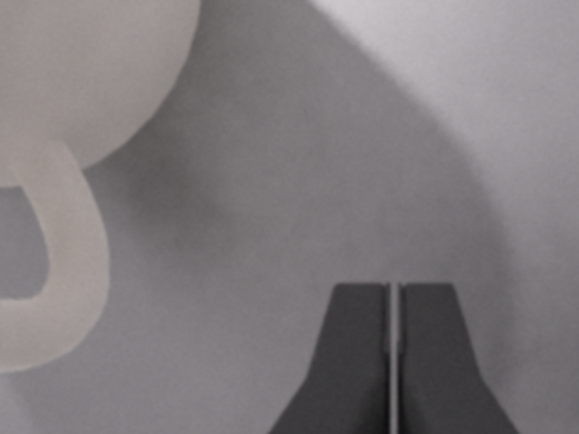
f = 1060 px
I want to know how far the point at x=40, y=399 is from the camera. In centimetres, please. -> approximately 22 cm
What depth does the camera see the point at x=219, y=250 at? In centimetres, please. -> approximately 21 cm
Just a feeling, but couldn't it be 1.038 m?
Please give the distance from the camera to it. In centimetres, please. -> approximately 21 cm
